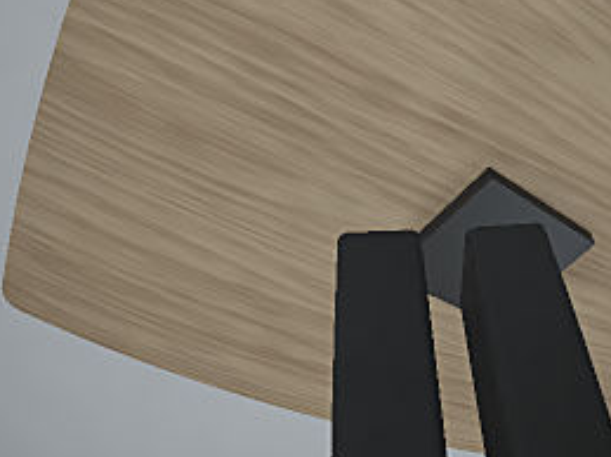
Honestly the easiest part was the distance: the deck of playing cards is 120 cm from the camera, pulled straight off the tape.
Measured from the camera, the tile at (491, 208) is 23 cm away.
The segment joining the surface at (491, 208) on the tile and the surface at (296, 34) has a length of 10.2 cm.
